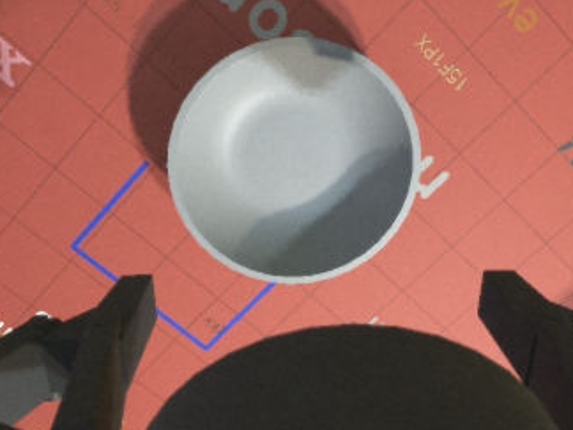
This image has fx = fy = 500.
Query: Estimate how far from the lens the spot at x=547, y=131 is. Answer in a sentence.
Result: The depth is 21.6 cm.
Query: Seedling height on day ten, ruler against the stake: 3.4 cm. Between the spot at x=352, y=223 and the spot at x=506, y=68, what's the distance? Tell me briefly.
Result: Looks like 8.9 cm.
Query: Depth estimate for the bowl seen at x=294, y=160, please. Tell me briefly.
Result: About 21.1 cm from the camera.
